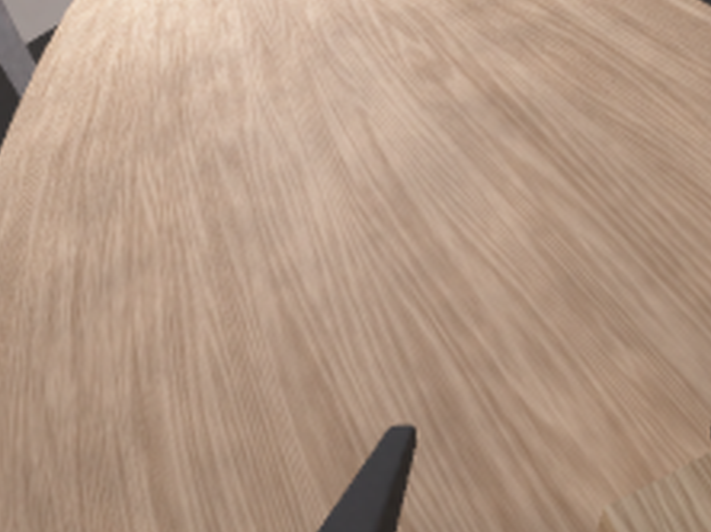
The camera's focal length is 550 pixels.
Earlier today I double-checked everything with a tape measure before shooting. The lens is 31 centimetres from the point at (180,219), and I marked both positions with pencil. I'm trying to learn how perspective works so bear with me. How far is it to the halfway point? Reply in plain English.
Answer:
Going by the figure you gave, it's 15.5 centimetres.
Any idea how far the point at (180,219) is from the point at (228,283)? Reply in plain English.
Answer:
Straight line: 6.8 centimetres.
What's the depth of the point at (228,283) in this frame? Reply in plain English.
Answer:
26.6 centimetres from the camera.
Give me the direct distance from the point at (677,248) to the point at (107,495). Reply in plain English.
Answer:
26.7 centimetres
